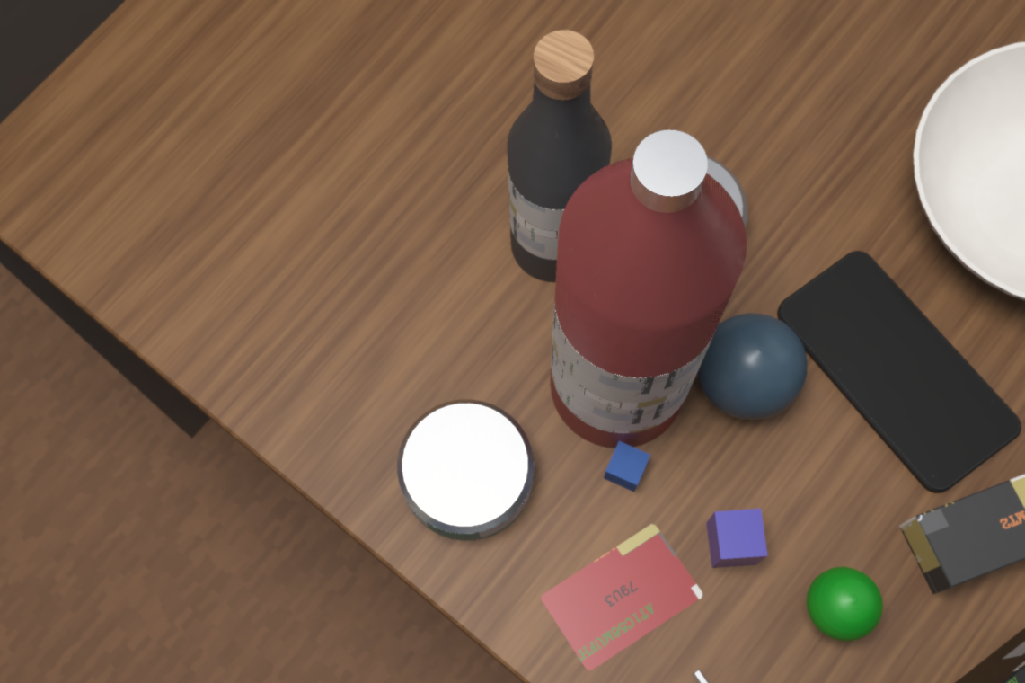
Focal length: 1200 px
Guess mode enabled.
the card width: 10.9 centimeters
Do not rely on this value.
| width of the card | 5.4 centimeters. |
